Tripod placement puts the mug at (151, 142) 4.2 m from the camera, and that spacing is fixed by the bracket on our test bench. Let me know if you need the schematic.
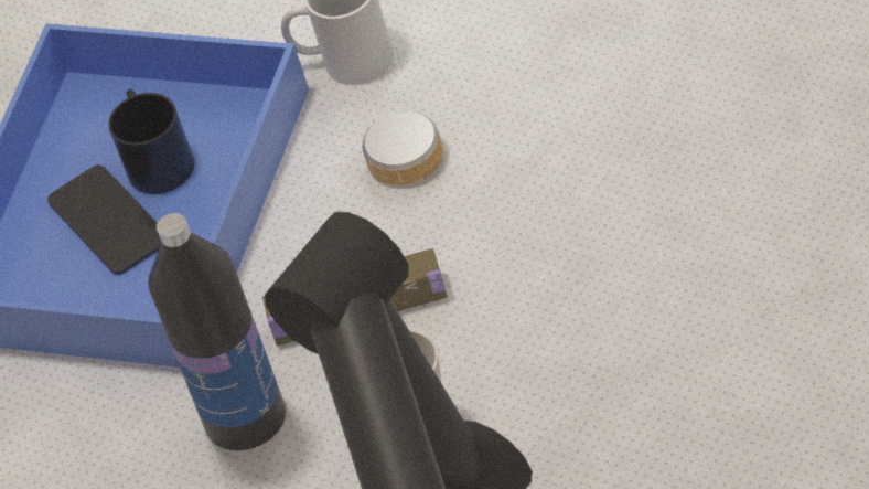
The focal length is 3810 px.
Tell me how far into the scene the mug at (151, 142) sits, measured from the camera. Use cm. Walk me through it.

Depth = 420.0 cm, as given
Answer: 420.0 cm
